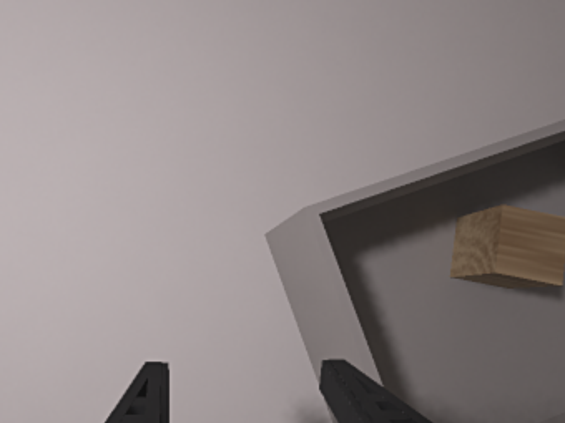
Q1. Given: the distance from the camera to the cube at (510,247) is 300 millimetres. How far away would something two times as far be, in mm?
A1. Going by the figure you gave, it's 600 millimetres.

